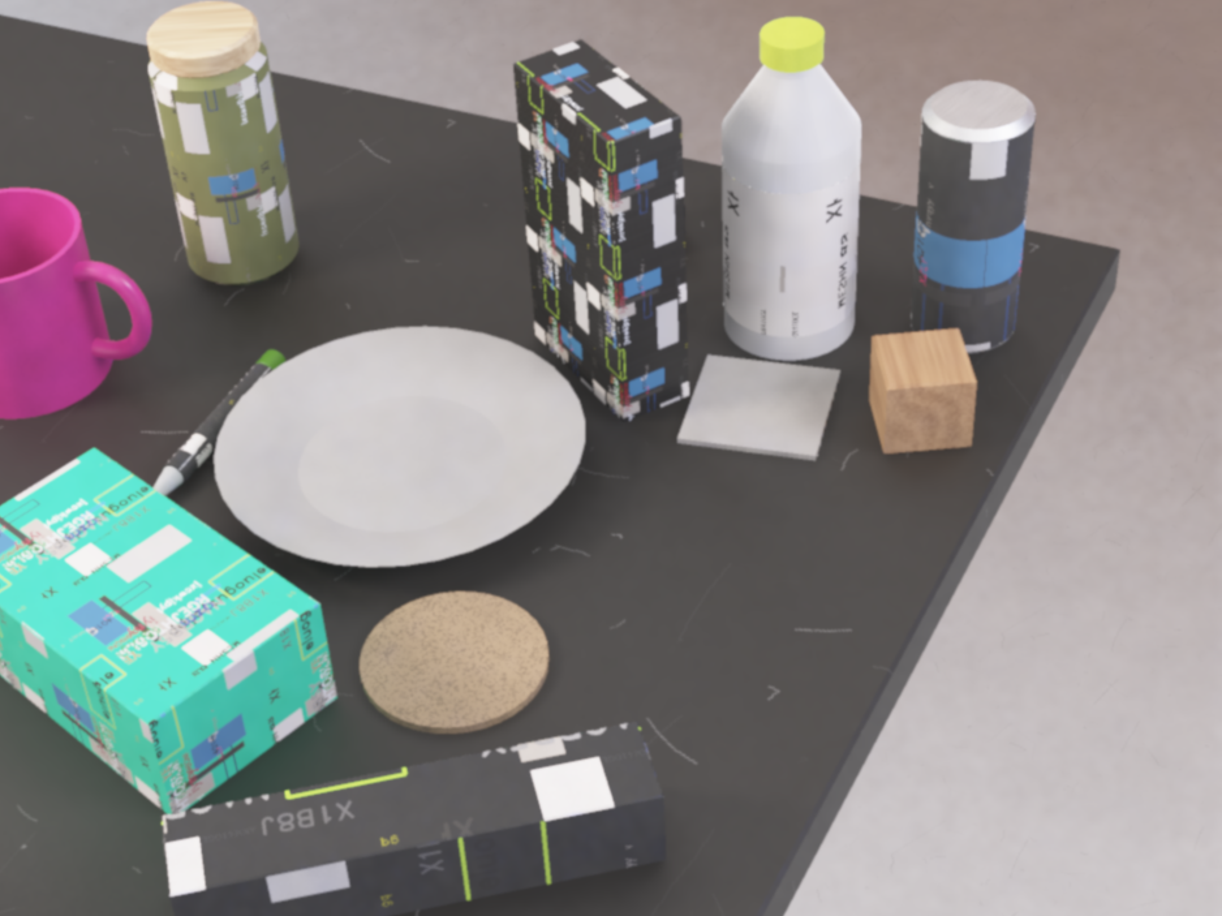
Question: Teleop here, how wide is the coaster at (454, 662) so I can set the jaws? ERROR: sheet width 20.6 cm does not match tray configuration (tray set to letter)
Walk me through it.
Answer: Distance ≈ 98.0 cm
Endpoints: (360, 662), (547, 662)
Span in pixels = 547 - 360 = 187 px
Focal length ≈ 2180 px
Real span = distance · span in pixels / focal length = 98.0 · 187 / 2180 = 8.4 cm
